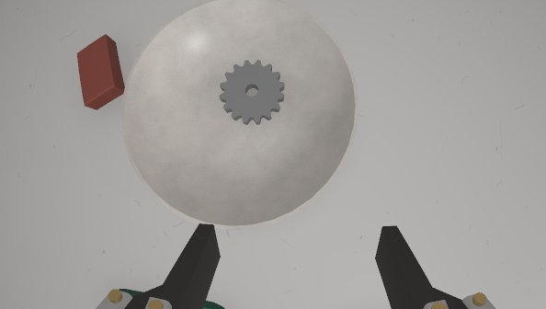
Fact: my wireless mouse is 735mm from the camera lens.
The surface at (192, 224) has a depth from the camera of 219mm.
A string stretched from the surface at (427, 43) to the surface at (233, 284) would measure 307mm.
